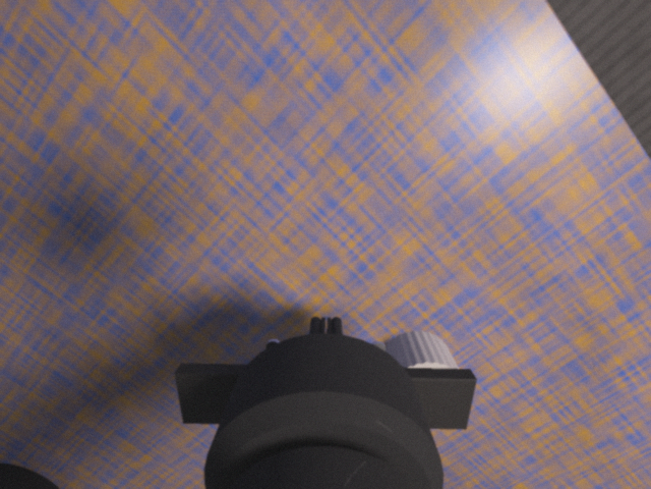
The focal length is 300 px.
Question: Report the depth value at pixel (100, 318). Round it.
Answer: 7 inches

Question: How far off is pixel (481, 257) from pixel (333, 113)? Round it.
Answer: 4 inches

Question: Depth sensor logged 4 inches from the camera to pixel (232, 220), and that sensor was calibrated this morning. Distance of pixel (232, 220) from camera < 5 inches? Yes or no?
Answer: yes

